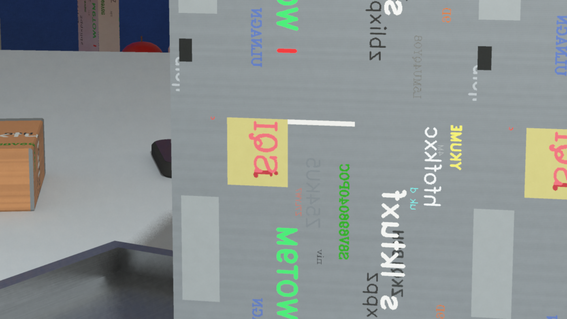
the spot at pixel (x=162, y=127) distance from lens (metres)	0.937
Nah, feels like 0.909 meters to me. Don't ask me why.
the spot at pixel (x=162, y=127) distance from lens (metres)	0.937
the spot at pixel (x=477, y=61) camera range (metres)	0.349
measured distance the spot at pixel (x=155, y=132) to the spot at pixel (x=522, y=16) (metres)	0.59
